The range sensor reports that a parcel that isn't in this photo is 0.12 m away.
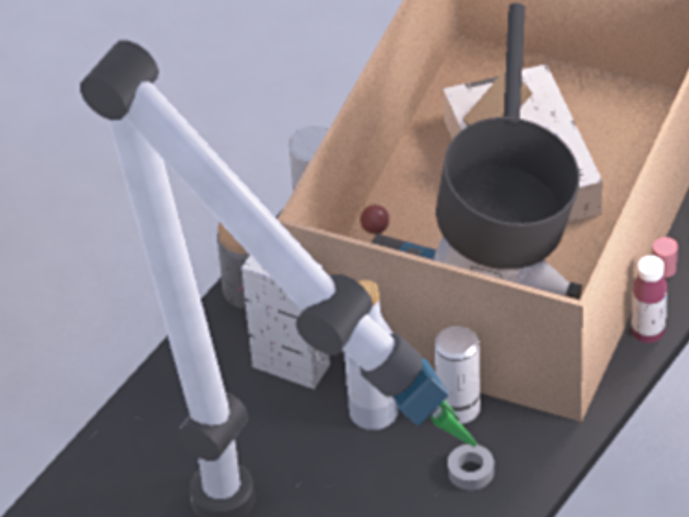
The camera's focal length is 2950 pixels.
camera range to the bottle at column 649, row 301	3.7 m
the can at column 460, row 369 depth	3.6 m
